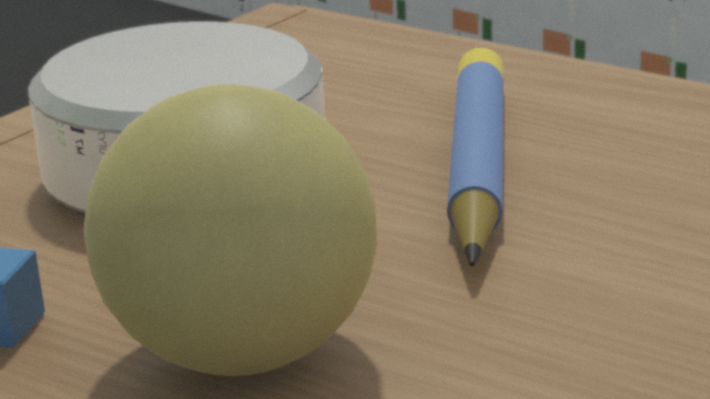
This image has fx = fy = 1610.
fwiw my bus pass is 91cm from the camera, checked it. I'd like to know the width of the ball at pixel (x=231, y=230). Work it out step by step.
Distance ≈ 35.8 cm
Edges: (127, 126), (333, 332)
Span in pixels = √((333 − 127)² + (332 − 126)²) = 291 px
Actual span = distance × span in pixels / focal length = 35.8 × 291 / 1610 = 6.5 cm
